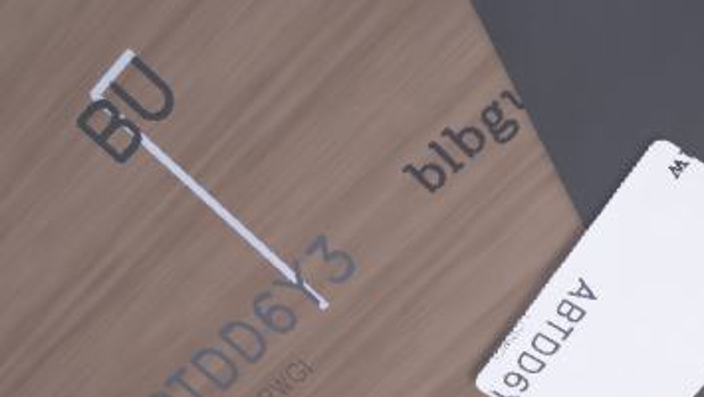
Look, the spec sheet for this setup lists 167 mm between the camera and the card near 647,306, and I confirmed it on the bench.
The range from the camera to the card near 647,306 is 167 mm.
